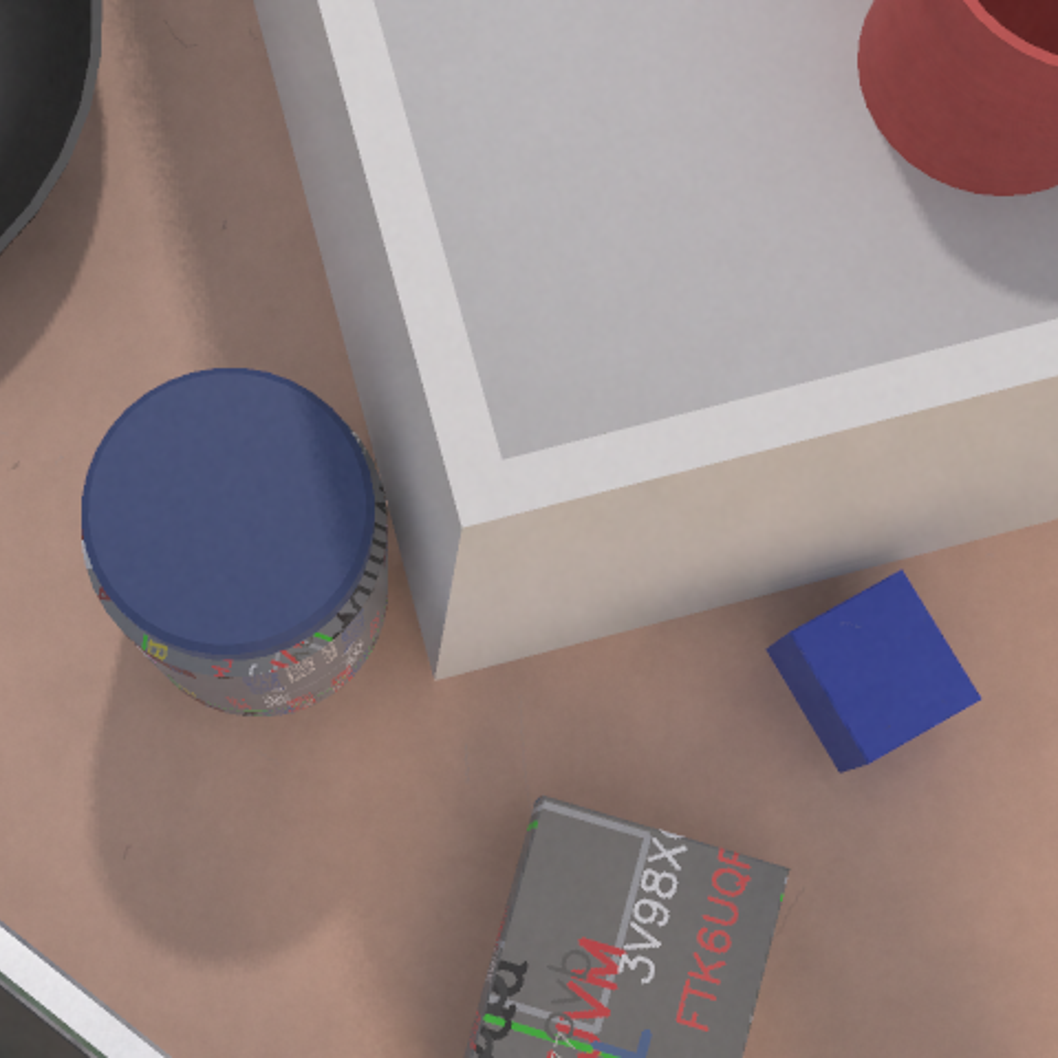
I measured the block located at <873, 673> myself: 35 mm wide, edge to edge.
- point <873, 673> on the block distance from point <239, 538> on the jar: 153 mm
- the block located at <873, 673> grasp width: 35 mm
